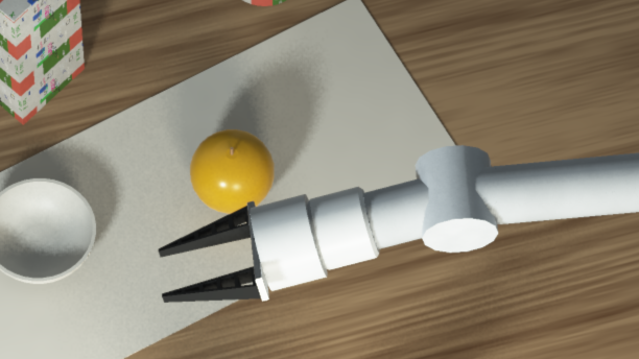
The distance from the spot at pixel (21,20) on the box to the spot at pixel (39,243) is 0.7 feet.
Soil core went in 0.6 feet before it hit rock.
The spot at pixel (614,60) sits 14.5 feet from the camera.
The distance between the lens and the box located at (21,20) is 13.9 feet.
